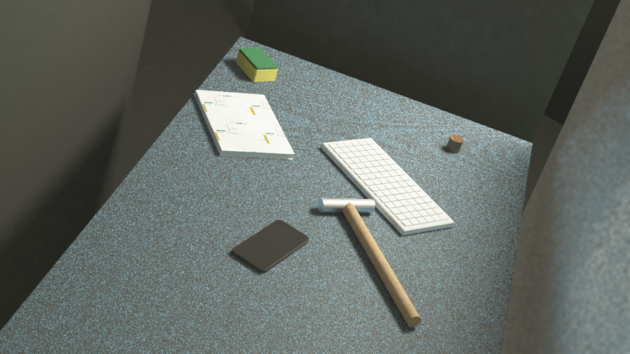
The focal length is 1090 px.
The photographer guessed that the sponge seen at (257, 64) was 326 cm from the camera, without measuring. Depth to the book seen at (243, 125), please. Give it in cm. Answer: 224 cm
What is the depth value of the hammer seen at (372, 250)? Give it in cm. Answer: 198 cm
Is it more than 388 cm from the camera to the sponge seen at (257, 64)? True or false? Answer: False
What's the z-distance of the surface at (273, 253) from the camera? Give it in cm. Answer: 192 cm
